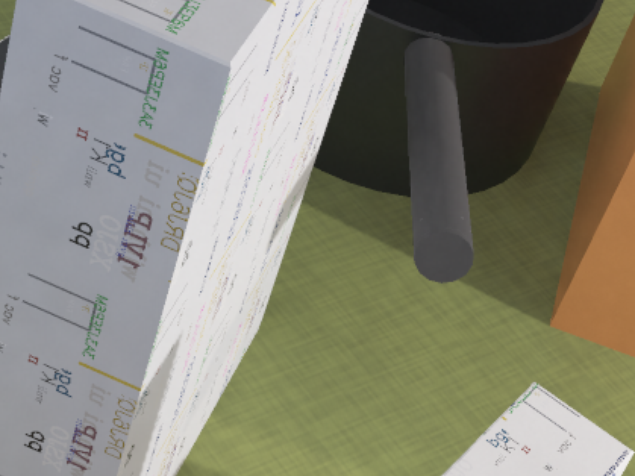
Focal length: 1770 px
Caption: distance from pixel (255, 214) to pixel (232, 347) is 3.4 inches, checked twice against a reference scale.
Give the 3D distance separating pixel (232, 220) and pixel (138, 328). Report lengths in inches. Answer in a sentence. Measured in 3D, the distance from pixel (232, 220) to pixel (138, 328) is 1.8 inches.
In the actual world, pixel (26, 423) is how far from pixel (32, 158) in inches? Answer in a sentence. The Euclidean distance from pixel (26, 423) to pixel (32, 158) measures 3 inches.
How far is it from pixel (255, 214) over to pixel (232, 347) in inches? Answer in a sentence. As the crow flies, pixel (255, 214) to pixel (232, 347) is 3.4 inches.
